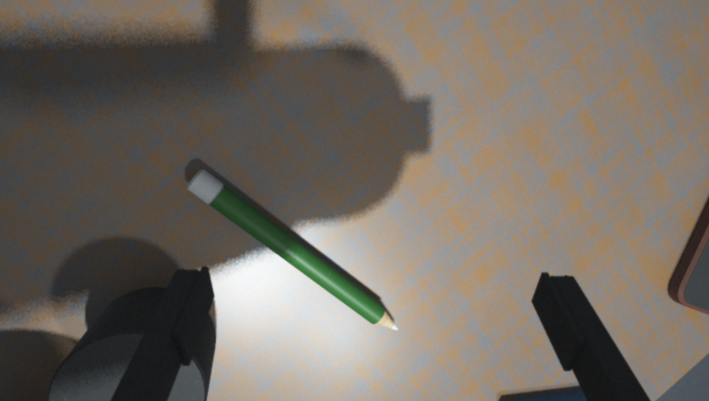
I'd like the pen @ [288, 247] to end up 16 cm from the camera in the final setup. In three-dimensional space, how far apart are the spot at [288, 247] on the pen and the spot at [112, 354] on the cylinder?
7.2 cm
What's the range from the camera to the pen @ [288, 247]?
17.8 cm
